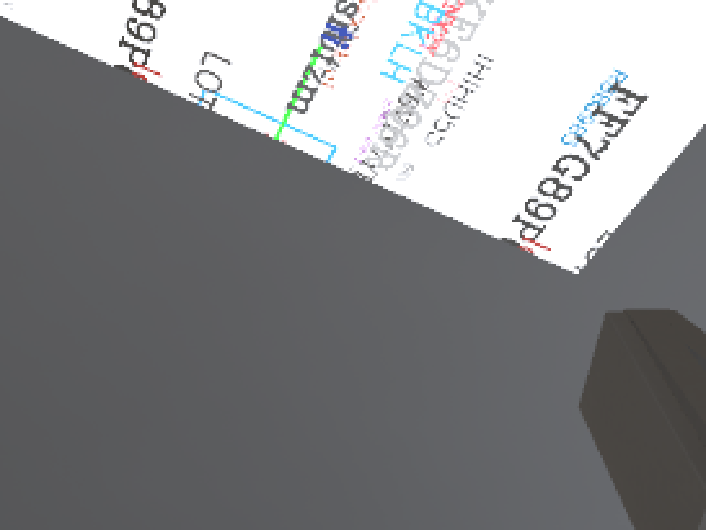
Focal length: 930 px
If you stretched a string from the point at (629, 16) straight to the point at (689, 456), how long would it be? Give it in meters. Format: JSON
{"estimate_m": 0.117}

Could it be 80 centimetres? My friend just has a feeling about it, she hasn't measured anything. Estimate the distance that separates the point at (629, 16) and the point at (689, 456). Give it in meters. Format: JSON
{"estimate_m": 0.117}

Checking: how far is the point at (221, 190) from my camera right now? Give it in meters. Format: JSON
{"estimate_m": 0.26}

